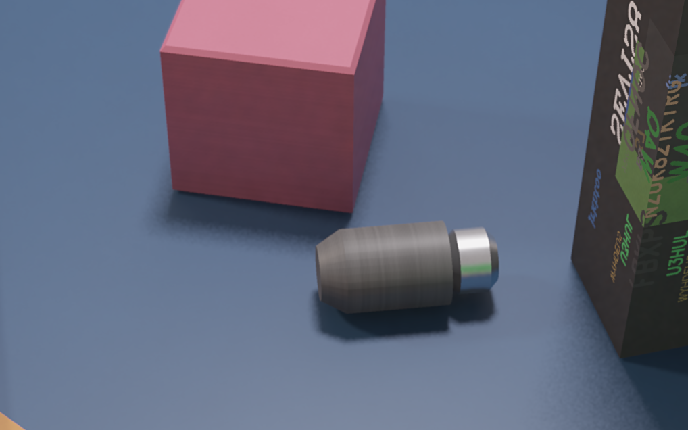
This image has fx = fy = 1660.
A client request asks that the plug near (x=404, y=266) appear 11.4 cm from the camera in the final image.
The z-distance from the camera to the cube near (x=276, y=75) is 46.5 cm.
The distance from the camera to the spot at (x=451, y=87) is 54.2 cm.
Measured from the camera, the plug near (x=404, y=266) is 45.4 cm away.
